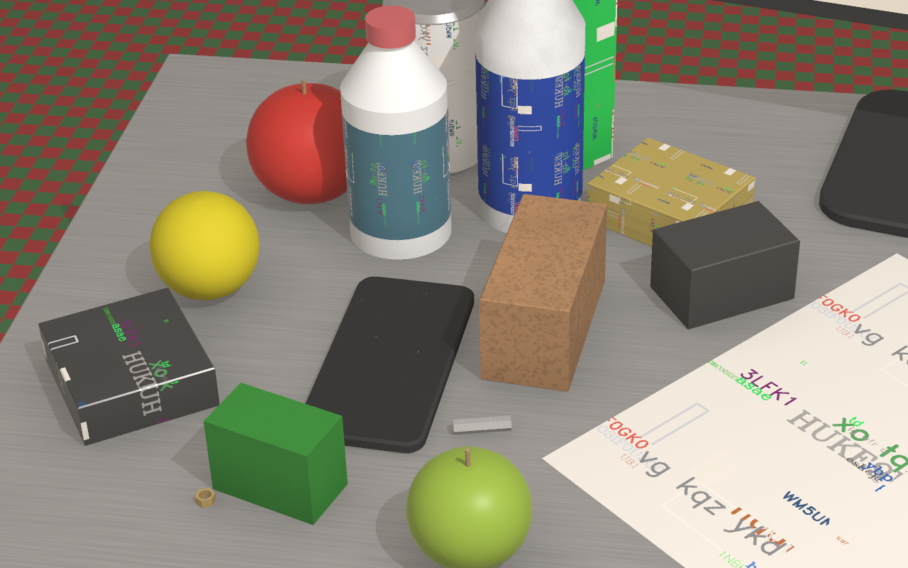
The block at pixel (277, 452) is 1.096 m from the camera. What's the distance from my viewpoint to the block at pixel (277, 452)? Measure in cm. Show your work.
Depth = 109.6 cm (your figure)
Answer: 109.6 cm
